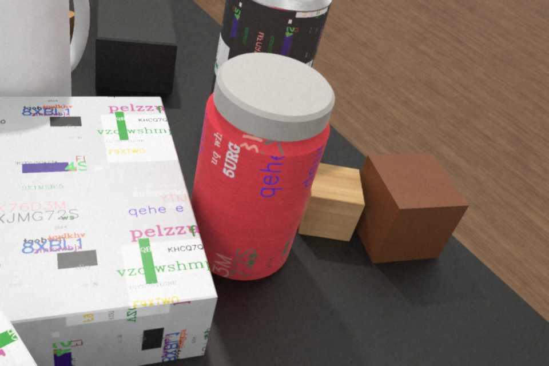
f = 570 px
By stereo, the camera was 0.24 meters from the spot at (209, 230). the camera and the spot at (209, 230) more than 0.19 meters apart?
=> yes
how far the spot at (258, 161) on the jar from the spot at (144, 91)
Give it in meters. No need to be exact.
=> 0.17 meters
